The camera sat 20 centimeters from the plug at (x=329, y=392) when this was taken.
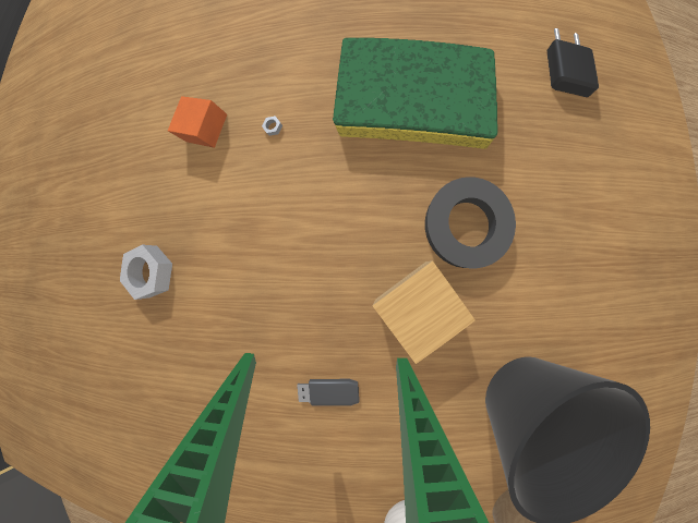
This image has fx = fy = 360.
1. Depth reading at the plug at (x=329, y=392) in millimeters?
200 mm.
